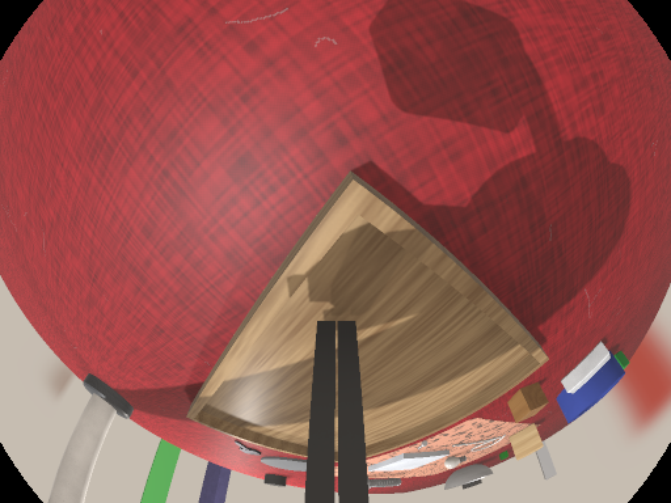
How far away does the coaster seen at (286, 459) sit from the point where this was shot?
22.7 cm
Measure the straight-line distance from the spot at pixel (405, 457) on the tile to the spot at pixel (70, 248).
38.7 cm
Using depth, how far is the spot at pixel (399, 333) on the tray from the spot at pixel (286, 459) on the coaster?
28.5 cm
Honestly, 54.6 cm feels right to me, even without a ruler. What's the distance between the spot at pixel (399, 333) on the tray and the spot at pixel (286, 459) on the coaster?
28.5 cm
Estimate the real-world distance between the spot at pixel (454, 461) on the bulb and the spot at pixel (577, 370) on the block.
25.2 cm
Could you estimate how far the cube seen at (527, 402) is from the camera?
13.6 cm
